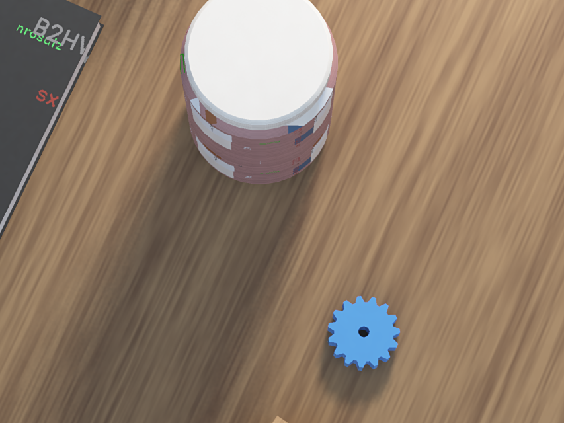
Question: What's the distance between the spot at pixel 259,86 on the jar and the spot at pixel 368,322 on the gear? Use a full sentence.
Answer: Measured point to point, the spot at pixel 259,86 on the jar and the spot at pixel 368,322 on the gear are 17.3 cm apart.

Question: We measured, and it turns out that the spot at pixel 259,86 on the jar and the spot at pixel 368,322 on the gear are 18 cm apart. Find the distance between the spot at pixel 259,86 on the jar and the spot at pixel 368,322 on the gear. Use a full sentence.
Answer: From the spot at pixel 259,86 on the jar to the spot at pixel 368,322 on the gear it is 18 cm.

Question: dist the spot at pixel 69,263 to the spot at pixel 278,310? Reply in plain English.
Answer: Straight-line distance, the spot at pixel 69,263 to the spot at pixel 278,310: 12.5 cm.

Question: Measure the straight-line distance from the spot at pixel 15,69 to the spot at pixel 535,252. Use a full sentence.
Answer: Between the spot at pixel 15,69 and the spot at pixel 535,252, the distance is 32.3 cm.

